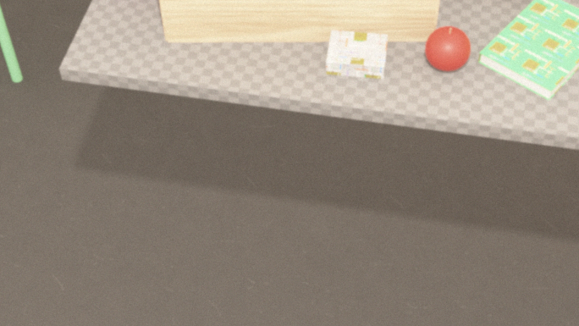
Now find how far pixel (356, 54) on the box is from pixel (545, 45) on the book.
About 0.31 m
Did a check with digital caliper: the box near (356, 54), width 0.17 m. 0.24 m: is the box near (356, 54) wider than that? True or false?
False
